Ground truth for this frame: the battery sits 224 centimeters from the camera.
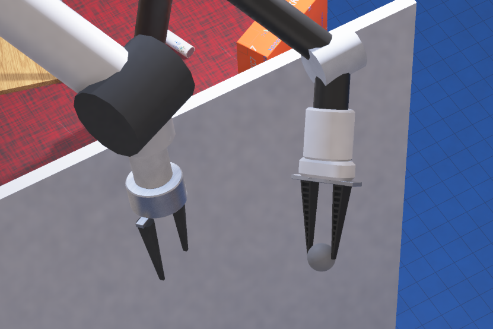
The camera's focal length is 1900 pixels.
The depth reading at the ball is 187 centimeters.
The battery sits 224 centimeters from the camera.
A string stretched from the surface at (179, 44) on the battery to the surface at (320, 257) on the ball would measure 47 centimeters.
